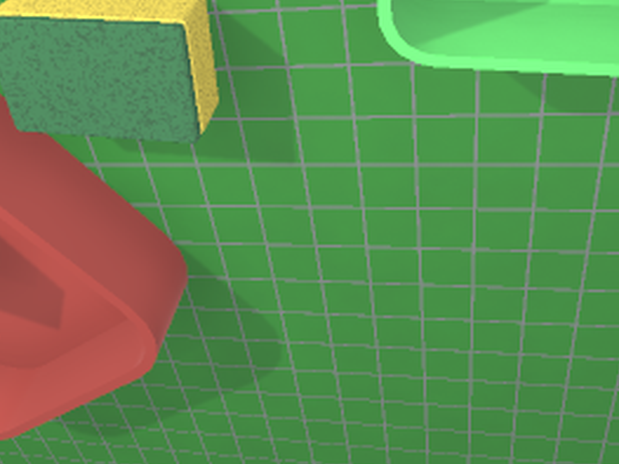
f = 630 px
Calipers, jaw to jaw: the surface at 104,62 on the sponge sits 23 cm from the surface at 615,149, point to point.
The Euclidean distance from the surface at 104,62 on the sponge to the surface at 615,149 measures 23 cm.
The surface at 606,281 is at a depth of 34.2 cm.
